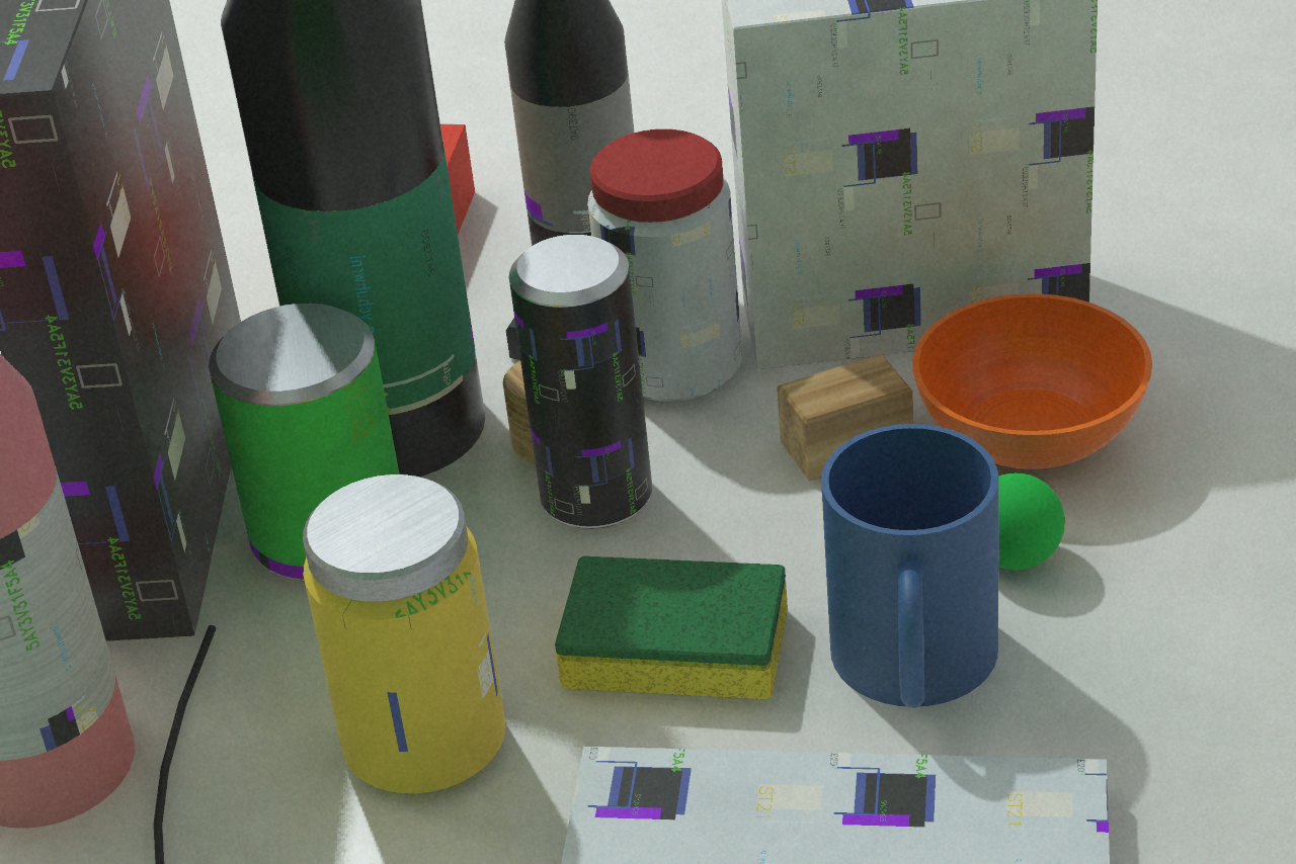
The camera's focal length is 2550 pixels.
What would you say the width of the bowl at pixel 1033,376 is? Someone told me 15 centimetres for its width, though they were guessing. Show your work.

Depth ≈ 119.0 cm
Endpoints: (915, 381), (1148, 381)
Span in the image = 1148 − 915 = 233 px
Real span = depth × span in the image / focal length = 119.0 × 233 / 2550 = 10.9 cm
